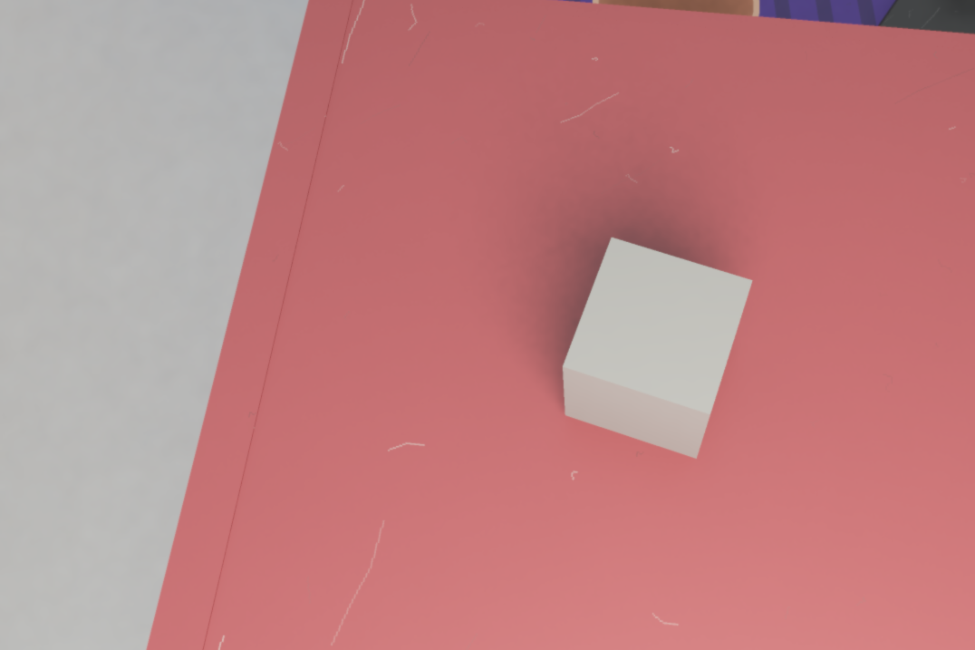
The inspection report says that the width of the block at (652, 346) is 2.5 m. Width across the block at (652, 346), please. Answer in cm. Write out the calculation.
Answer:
2.5 m can't be right, so I'll go by the picture.
Depth ≈ 18.8 cm
Edge pixels: (579, 323), (724, 369)
Apparent size = √((724 - 579)² + (369 - 323)²) = 152 px
Focal length ≈ 1140 px
True size = depth · apparent size / focal length = 18.8 · 152 / 1140 = 2.5 cm
